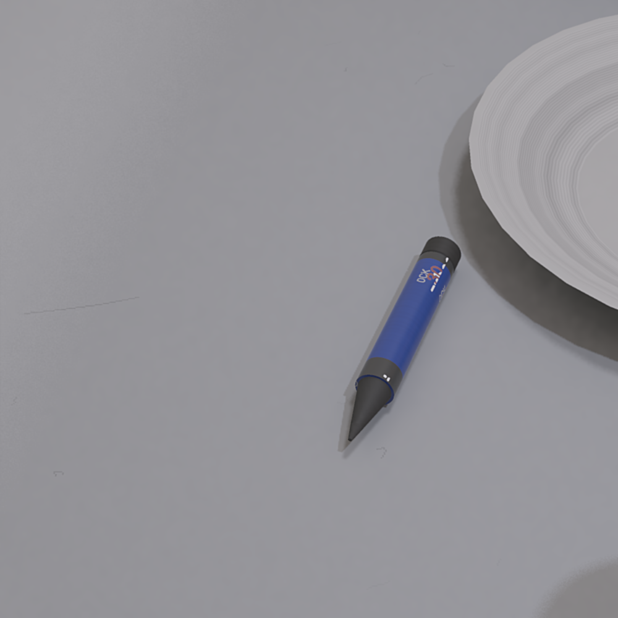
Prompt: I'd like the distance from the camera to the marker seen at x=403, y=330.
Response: 588 millimeters, roughly.

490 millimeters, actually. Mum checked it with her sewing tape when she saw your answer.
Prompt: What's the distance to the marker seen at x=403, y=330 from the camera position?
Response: I'll go with the given 490 millimeters.

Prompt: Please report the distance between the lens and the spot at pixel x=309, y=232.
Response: The camera is 539 millimeters from the spot at pixel x=309, y=232.

